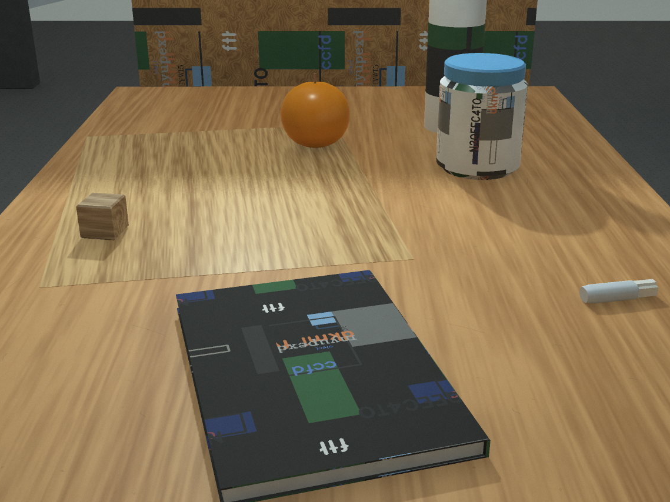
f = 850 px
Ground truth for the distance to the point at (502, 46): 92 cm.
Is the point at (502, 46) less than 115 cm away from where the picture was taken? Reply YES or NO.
YES.
